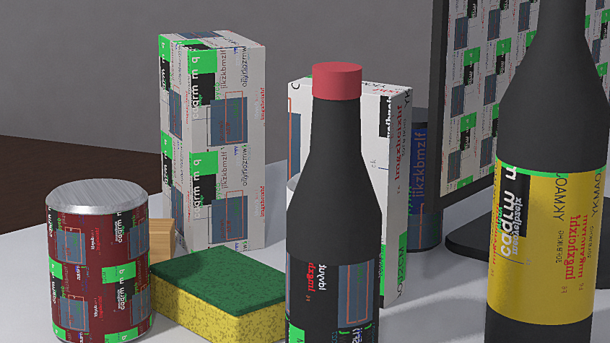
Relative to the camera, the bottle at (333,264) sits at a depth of 27 inches.
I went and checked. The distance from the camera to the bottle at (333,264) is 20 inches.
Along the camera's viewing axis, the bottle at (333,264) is 20 inches out.
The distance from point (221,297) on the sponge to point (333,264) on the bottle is 5 inches.
